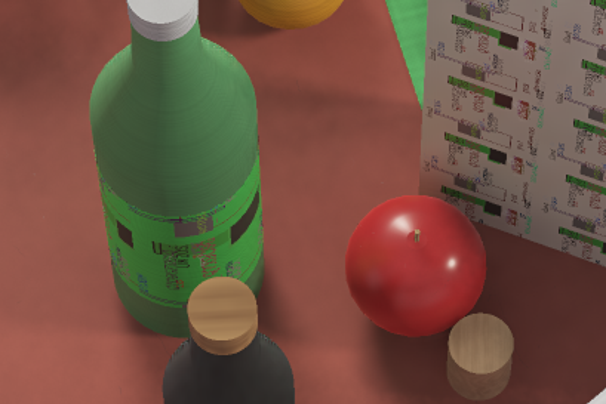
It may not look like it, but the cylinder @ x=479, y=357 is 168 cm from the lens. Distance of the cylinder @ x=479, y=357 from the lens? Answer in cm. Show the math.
Distance ≈ 168.0 cm, as given
No estimate is needed, so the answer is 168.0 cm.
